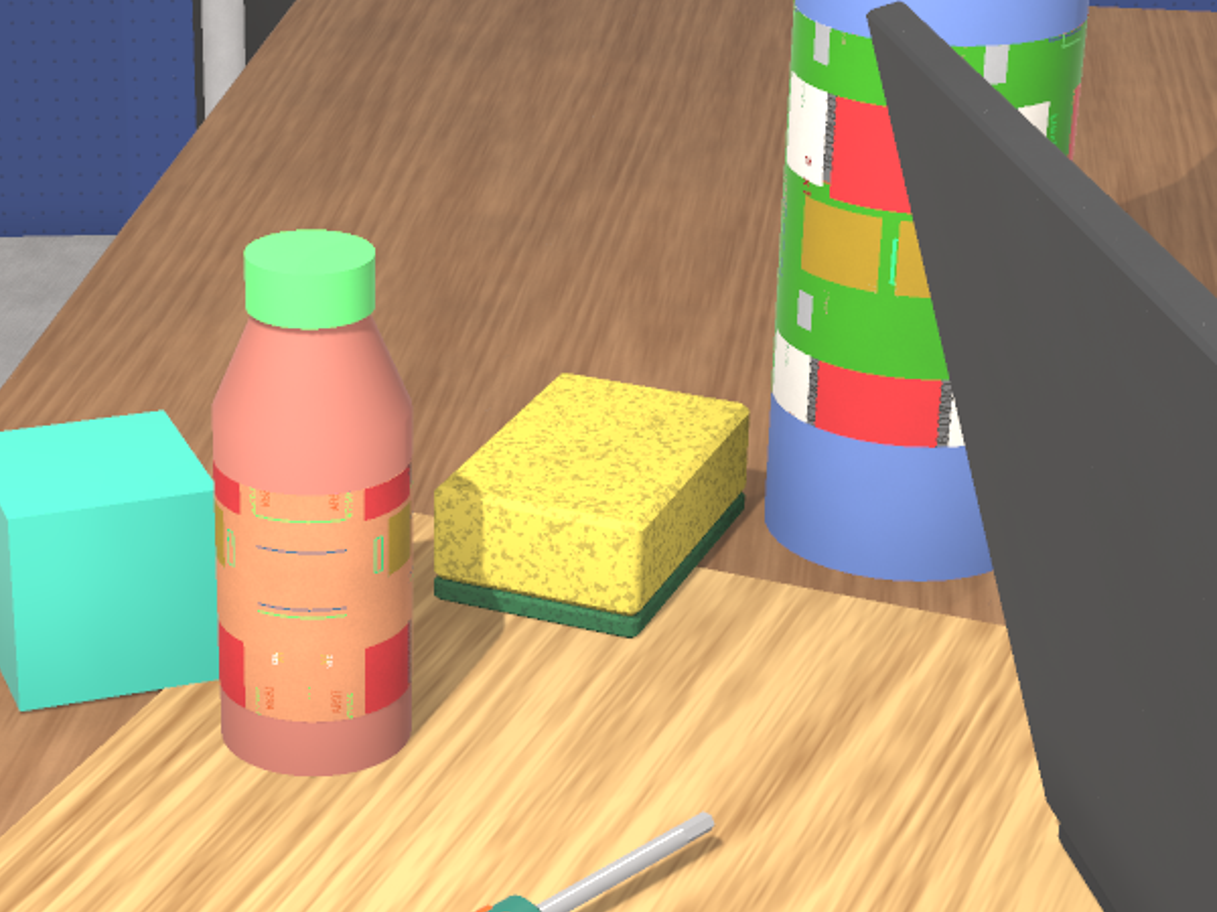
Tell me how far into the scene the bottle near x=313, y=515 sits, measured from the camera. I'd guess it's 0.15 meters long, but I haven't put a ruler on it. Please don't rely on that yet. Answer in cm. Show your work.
Physical span ≈ 13.0 cm
Endpoints: (311, 230), (311, 775)
Apparent span = 775 − 230 = 545 px
Focal length ≈ 2930 px
Distance from the camera = focal length × physical span / apparent span = 2930 × 13.0 / 545 = 69.9 cm
